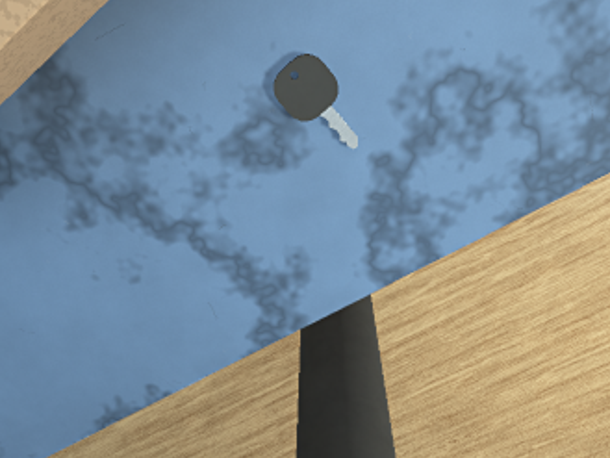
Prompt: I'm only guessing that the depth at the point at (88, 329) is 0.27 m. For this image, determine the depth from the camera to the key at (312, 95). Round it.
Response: 0.29 m

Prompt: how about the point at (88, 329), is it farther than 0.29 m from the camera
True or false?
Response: true

